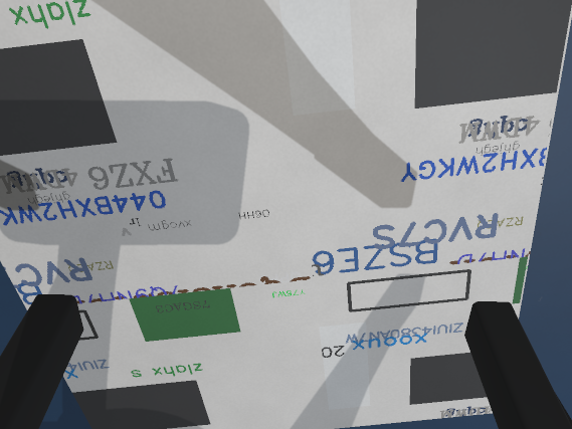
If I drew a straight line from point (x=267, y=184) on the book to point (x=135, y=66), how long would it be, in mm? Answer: About 44 mm.
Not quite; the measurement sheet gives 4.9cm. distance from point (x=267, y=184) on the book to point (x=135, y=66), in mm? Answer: 49 mm.
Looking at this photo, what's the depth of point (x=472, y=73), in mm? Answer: About 144 mm.
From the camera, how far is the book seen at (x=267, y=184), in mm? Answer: About 162 mm.
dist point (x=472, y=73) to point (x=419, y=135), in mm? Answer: About 21 mm.
